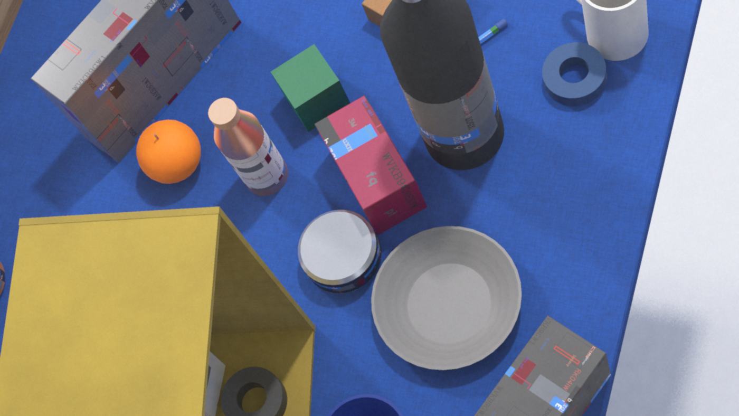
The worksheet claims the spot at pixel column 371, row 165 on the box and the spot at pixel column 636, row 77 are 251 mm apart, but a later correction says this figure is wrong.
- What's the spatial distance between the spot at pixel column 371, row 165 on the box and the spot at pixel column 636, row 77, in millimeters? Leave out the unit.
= 306
